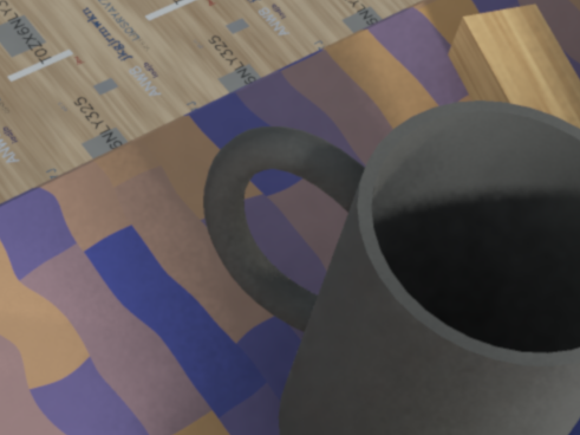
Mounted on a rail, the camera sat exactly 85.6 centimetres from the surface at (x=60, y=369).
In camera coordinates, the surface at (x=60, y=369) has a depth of 85.6 centimetres.
